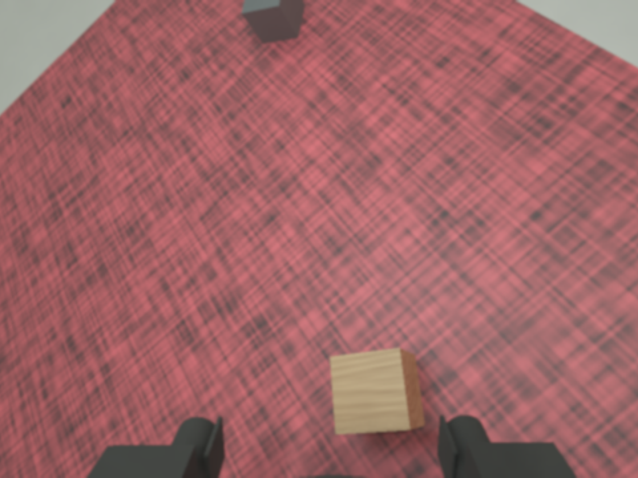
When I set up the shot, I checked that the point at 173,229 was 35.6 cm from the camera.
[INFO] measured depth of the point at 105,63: 47.1 cm
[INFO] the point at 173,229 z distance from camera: 35.6 cm
